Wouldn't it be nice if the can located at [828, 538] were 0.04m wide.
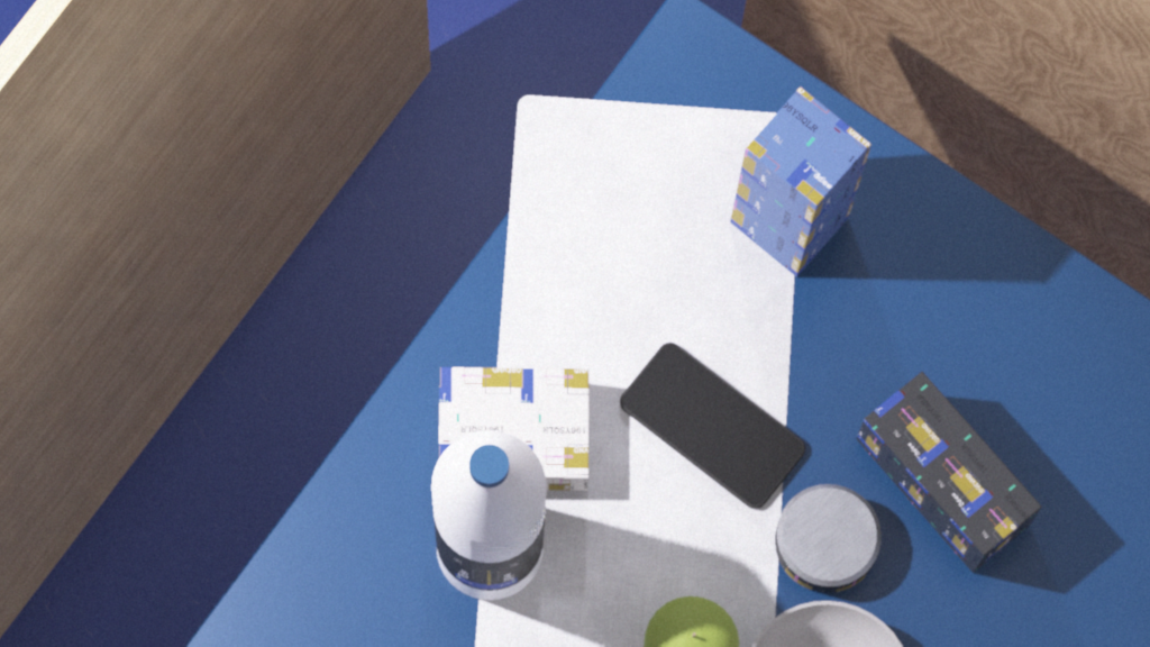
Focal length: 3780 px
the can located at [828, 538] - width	0.08m
